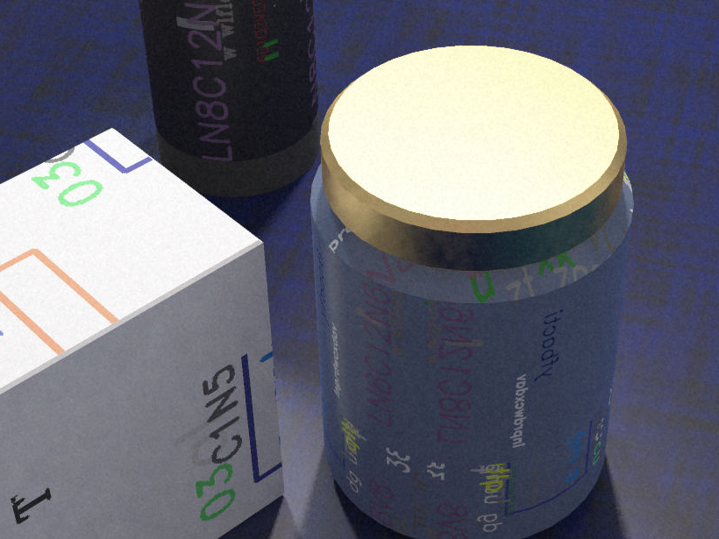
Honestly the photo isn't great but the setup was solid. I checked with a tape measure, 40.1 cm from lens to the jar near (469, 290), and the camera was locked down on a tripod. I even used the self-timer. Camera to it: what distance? 40.1 cm
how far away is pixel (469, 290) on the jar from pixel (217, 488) 10.8 cm
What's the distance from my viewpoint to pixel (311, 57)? 58.1 cm
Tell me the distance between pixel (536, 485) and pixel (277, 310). 13.2 cm
